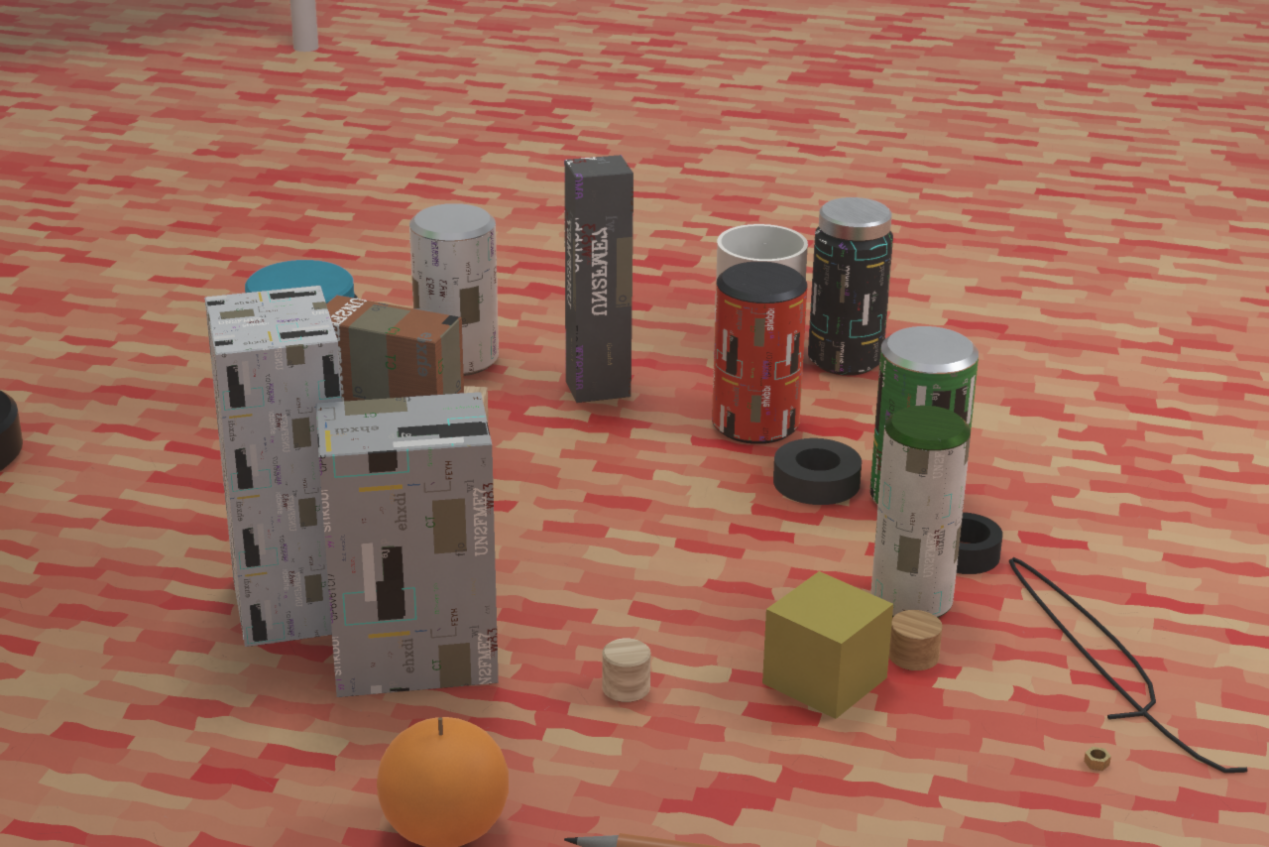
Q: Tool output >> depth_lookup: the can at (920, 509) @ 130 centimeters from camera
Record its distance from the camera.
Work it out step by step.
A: Distance = 130.0 cm (your figure)
There's nothing to calculate: the depth is 130.0 cm.
